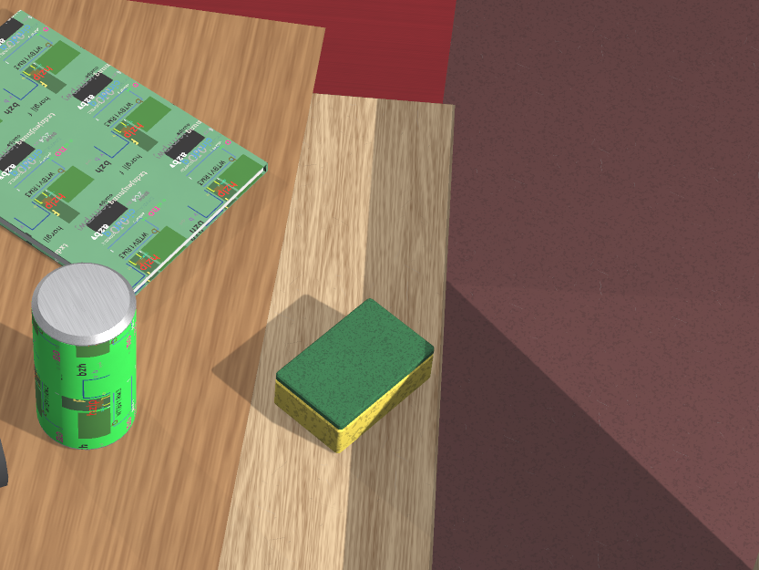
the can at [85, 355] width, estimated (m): 0.06
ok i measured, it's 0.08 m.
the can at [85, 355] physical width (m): 0.08
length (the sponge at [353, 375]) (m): 0.12
